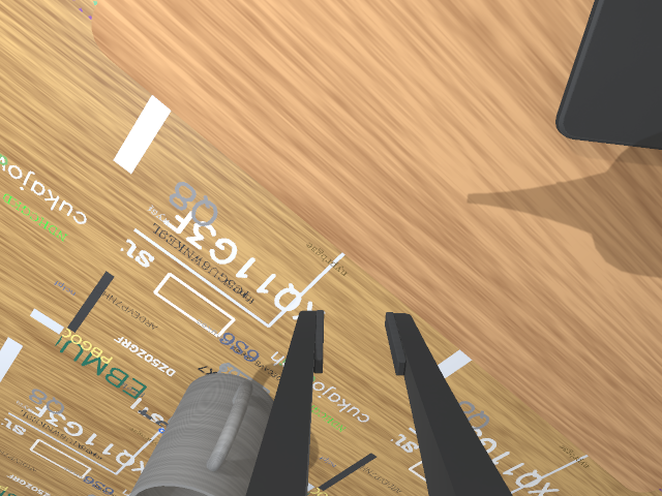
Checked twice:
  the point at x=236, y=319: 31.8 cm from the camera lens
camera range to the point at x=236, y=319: 31.8 cm
